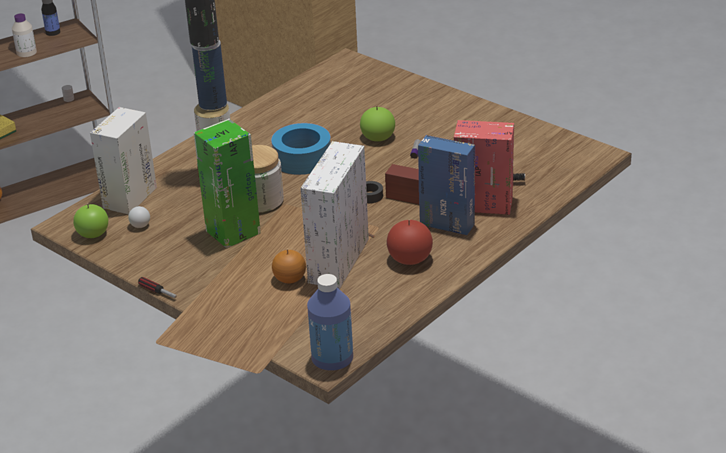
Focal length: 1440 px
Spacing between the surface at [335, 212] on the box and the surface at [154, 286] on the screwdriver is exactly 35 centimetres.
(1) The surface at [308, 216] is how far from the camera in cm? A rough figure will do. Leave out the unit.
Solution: 240
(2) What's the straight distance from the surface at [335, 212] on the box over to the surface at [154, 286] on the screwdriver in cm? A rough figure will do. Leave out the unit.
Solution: 35
